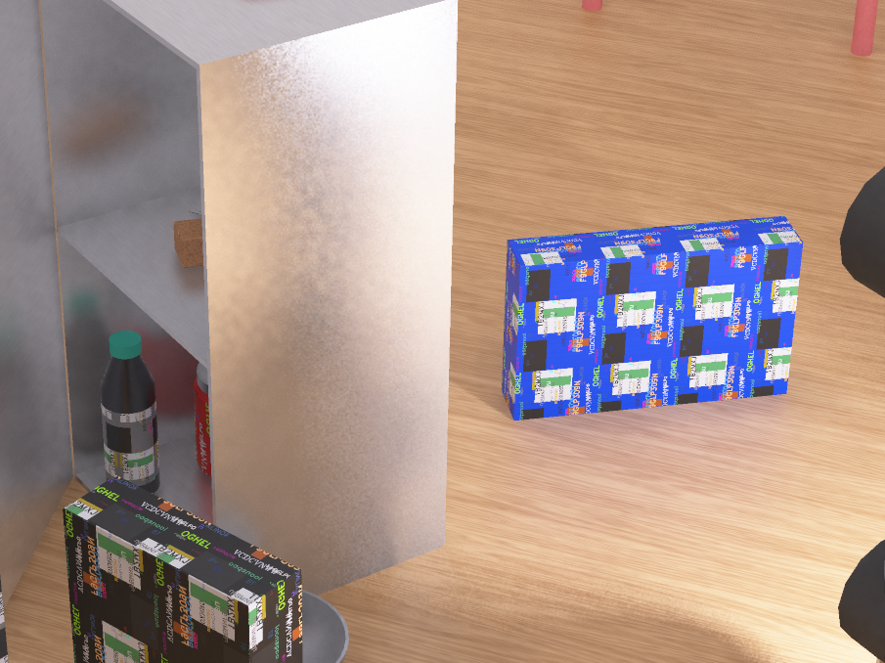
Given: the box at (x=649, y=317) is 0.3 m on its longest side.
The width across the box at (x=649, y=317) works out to 0.2 m.
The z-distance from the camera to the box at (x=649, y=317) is 2.4 m.
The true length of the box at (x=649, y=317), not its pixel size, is 0.3 m.
